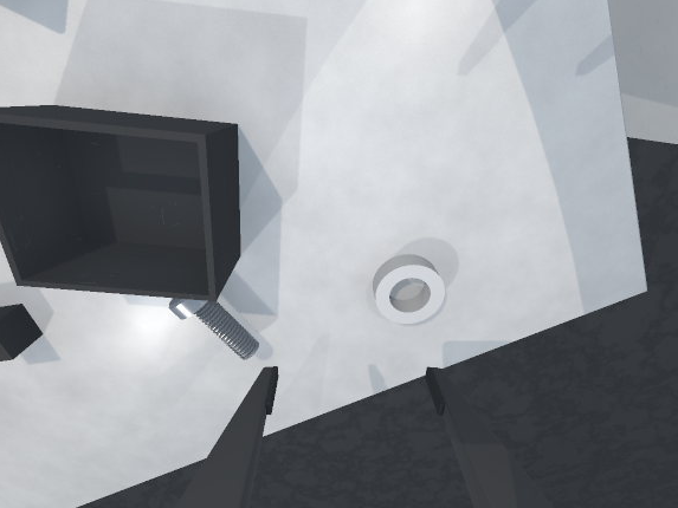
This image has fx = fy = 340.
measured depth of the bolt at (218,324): 264 mm
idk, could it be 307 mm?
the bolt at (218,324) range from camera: 264 mm
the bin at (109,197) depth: 243 mm
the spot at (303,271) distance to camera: 276 mm
